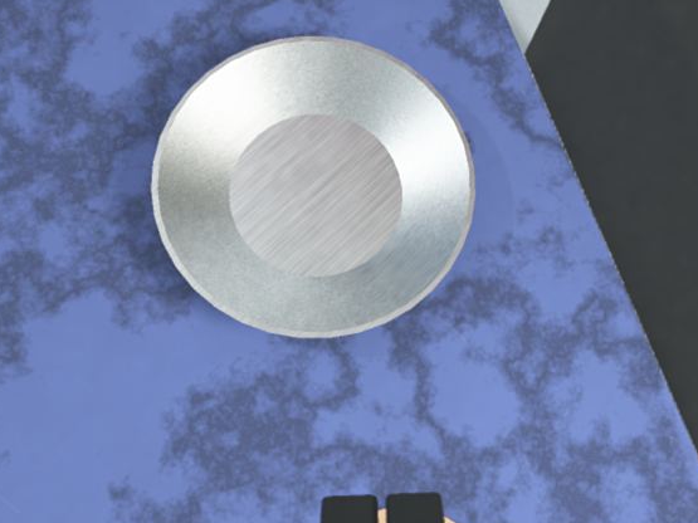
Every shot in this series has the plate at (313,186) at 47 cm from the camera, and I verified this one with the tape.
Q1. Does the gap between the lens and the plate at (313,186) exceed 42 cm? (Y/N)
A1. Y.

